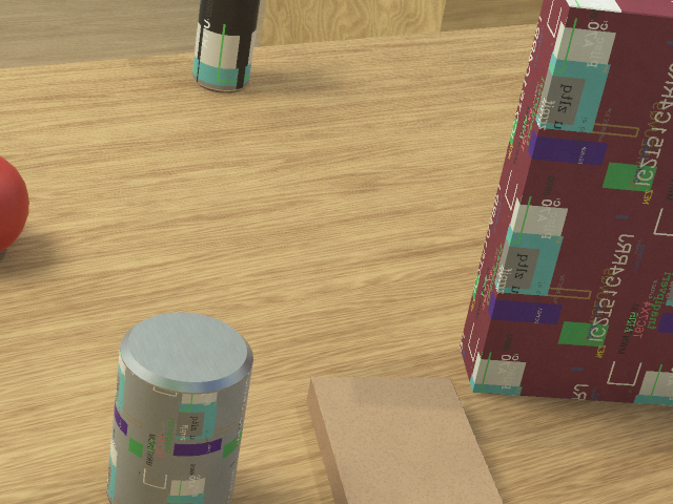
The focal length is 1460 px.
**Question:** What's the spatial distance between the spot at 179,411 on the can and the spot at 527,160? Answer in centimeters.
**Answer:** 28.2 centimeters.

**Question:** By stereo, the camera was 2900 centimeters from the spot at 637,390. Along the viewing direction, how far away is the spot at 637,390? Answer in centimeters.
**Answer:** I think there's been a mix-up: it looks like 101.4 centimeters, not 2900 centimeters.

